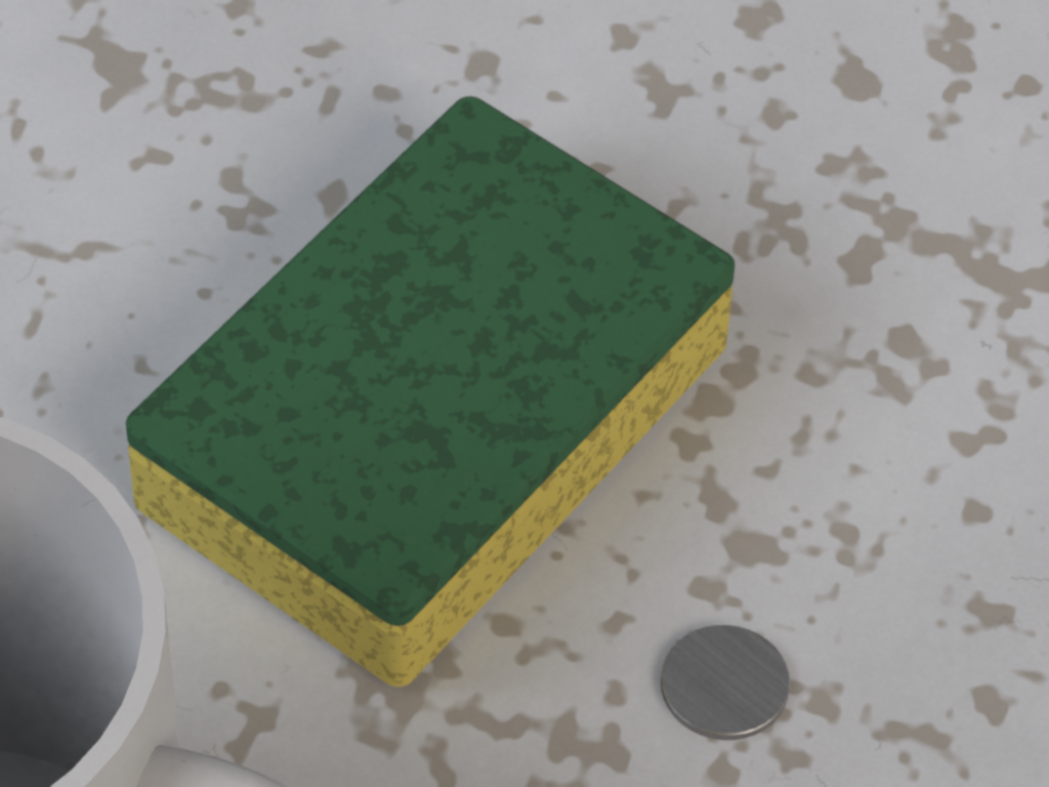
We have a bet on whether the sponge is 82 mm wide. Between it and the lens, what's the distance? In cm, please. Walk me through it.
True span: about 6.2 cm
Edge pixels: (297, 253), (571, 512)
Span in the image = sqrt((571 - 297)^2 + (512 - 253)^2) = 377 px
Focal length: about 3910 px
Depth = focal length * true span / span in the image = 3910 * 6.2 / 377 = 64.3 cm
